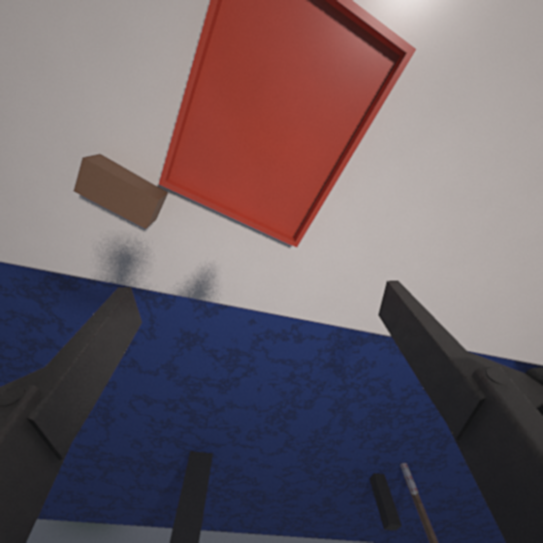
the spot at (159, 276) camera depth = 41 centimeters.
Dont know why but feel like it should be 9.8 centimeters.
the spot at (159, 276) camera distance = 41 centimeters.
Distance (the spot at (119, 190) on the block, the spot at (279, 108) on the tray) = 20.8 centimeters.
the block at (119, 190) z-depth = 30.9 centimeters.
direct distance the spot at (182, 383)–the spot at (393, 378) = 151.2 centimeters.
